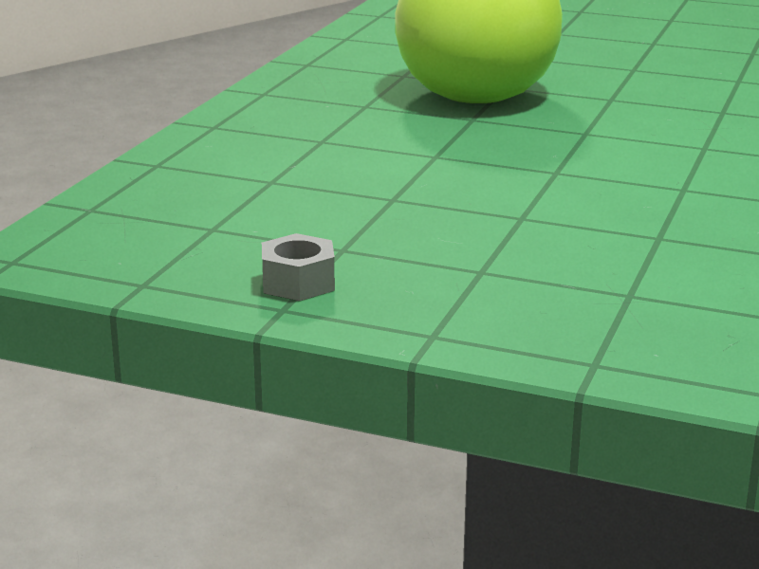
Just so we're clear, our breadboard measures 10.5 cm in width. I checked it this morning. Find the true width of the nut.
2.5 cm
